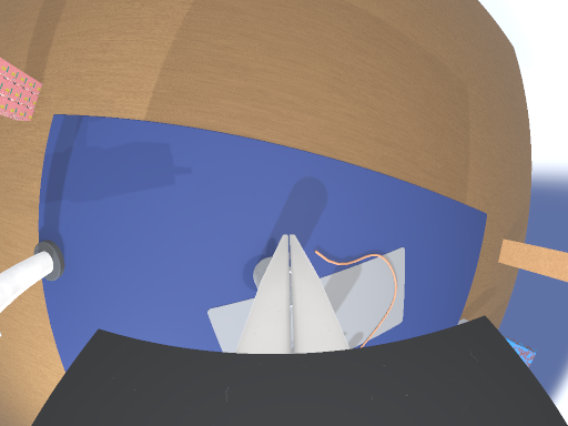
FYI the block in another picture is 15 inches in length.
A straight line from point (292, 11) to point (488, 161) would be 92 inches long.
